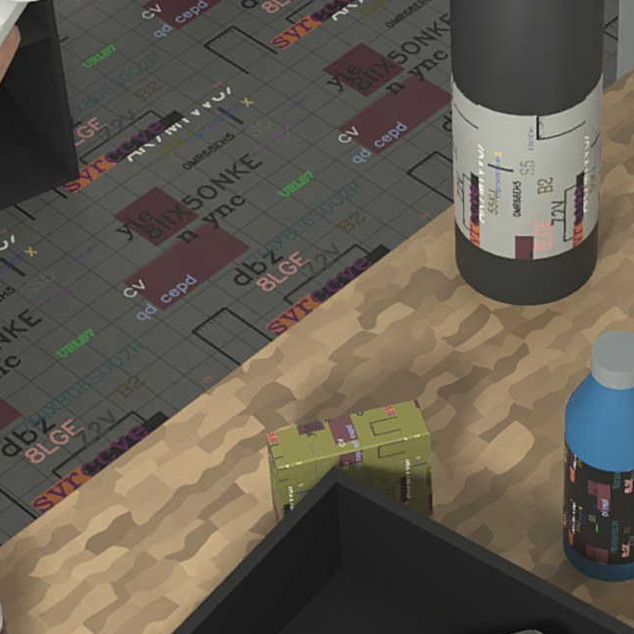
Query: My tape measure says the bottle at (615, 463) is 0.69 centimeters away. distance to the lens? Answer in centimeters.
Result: About 145 centimeters, going by the photo. Is 0.69 centimeters a typo?
